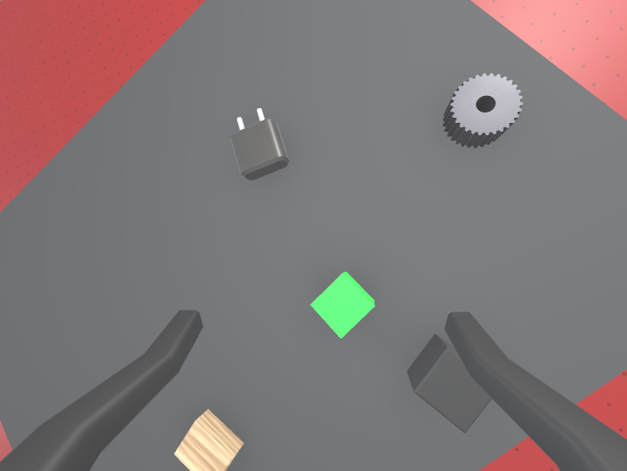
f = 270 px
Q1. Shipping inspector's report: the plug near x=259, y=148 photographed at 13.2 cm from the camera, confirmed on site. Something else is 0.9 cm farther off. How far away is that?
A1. 14.1 cm

